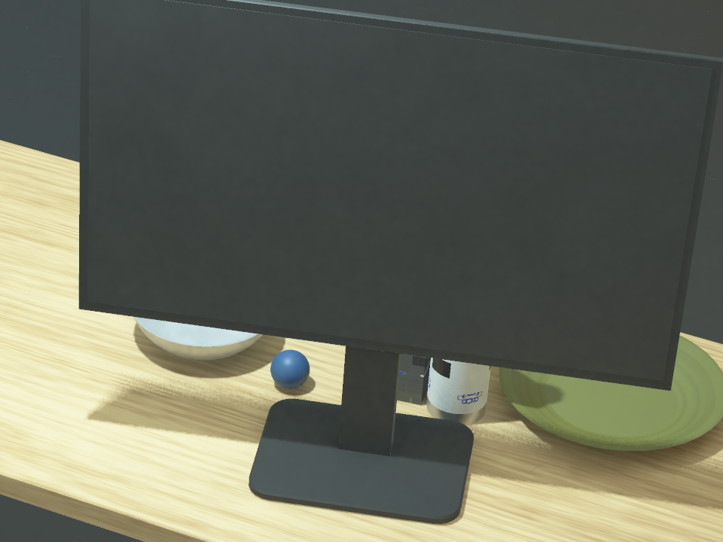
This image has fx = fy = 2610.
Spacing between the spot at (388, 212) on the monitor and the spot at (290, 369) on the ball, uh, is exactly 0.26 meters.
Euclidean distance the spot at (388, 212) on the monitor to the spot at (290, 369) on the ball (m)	0.26
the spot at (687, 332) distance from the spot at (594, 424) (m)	1.13
